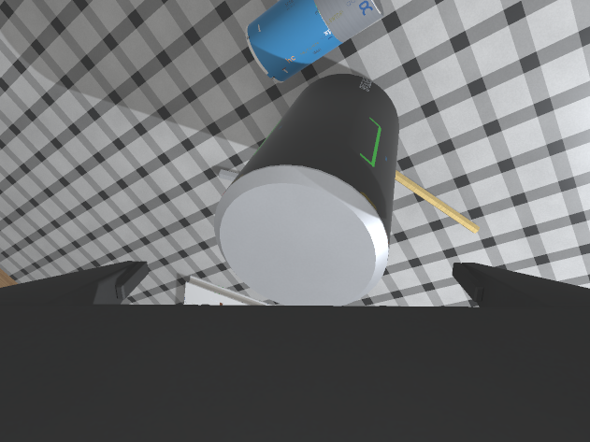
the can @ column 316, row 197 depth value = 12.3 cm
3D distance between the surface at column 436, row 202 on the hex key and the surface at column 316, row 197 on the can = 14.5 cm
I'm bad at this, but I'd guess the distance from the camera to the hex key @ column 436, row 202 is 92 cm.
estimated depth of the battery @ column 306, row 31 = 17.9 cm
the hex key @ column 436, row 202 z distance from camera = 24.3 cm
